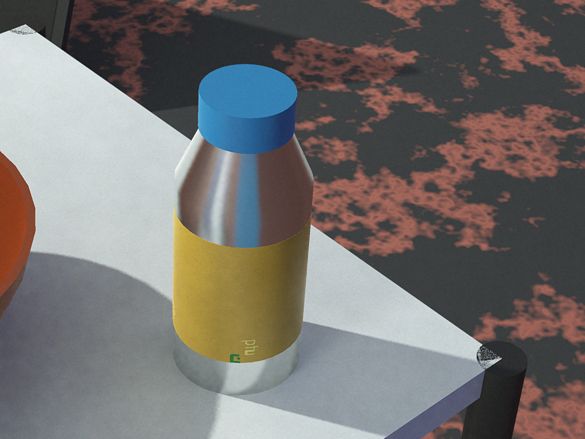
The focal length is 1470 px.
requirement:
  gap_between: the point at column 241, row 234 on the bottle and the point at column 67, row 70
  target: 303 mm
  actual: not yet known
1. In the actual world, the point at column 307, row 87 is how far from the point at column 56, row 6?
about 197 mm
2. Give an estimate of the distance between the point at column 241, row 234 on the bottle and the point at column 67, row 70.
about 223 mm
